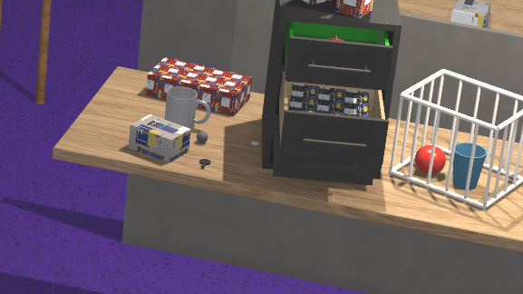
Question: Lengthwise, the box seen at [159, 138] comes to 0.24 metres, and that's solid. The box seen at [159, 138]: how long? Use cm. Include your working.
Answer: Physical size = 24.0 cm (given)
So the length is 24.0 cm.
